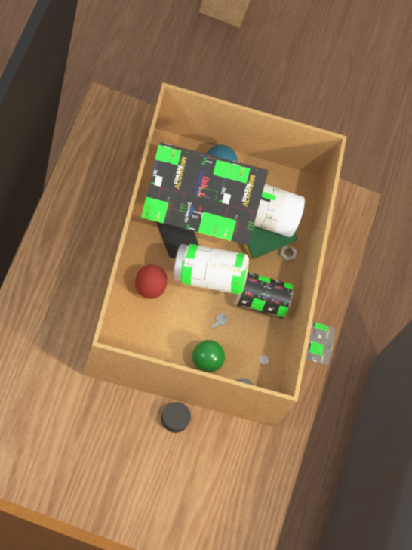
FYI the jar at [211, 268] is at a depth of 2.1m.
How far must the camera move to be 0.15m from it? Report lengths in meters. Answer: It works out to 1.95m.
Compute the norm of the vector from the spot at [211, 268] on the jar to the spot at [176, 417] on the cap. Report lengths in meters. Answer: From the spot at [211, 268] on the jar to the spot at [176, 417] on the cap it is 0.26m.
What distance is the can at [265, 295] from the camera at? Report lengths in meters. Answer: Along the camera's viewing axis, the can at [265, 295] is 2.16m out.
